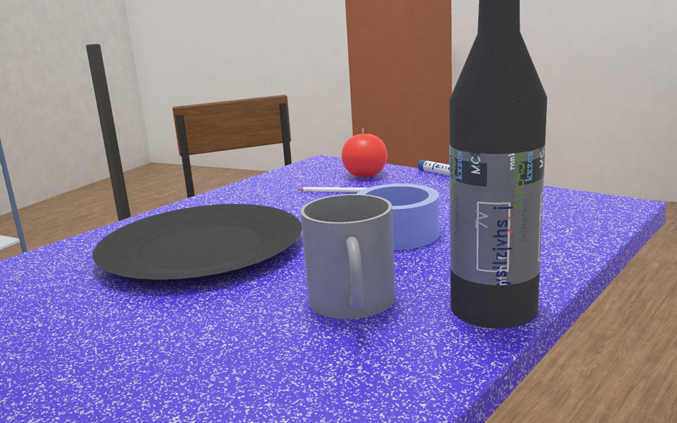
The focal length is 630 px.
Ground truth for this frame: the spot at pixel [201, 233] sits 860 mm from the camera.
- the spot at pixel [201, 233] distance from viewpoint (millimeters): 860
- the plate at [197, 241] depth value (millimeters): 832
